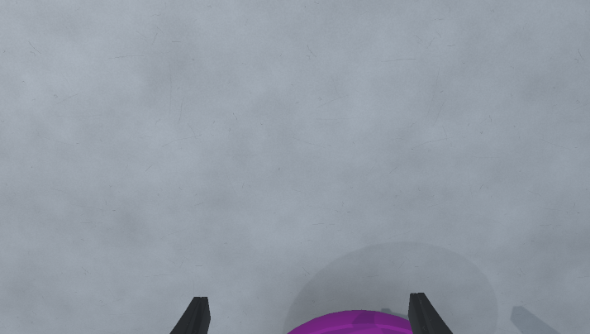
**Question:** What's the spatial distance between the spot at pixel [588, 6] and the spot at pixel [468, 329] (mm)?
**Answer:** around 238 mm

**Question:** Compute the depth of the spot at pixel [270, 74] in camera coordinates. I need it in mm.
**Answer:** around 269 mm

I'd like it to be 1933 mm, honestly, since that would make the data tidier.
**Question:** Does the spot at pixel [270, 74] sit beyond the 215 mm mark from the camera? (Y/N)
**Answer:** Y

